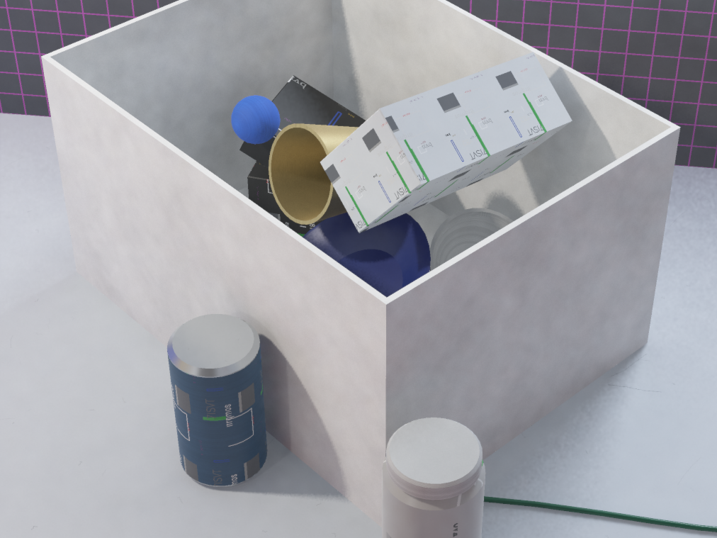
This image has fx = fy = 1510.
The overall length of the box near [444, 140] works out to 18.8 cm.
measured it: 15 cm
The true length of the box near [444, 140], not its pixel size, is 15 cm.
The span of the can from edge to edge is 5.1 cm.
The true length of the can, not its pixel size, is 10.6 cm.
